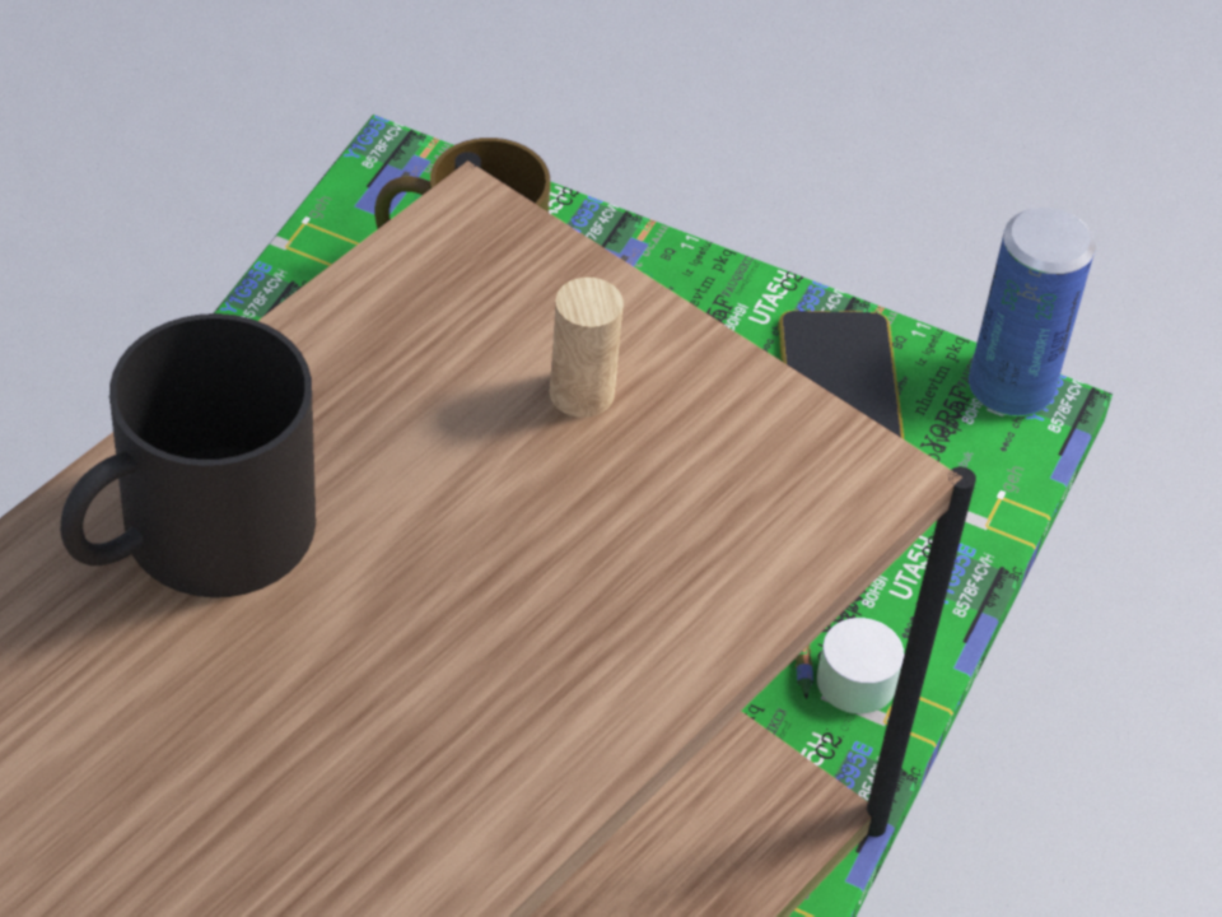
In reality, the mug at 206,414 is 0.09 metres wide.
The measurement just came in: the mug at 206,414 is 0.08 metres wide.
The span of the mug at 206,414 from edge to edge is 0.08 metres.
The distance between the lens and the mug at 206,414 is 1.06 metres.
